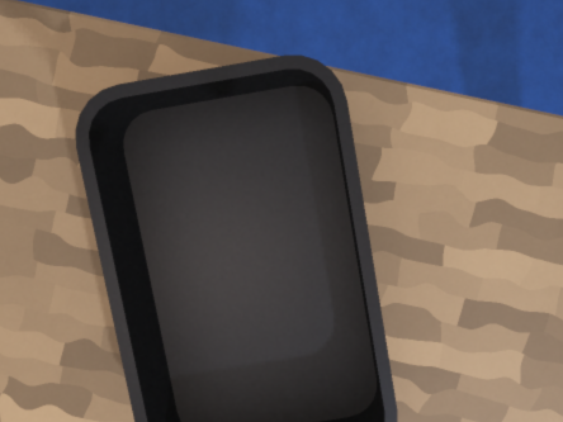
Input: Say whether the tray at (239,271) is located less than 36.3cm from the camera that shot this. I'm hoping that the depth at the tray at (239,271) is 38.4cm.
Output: Yes.
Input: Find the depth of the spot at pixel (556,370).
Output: ~27.1cm.
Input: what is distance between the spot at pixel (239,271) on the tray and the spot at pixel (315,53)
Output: ~96.6cm.
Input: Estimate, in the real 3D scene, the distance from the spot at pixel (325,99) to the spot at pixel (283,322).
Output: ~12.1cm.
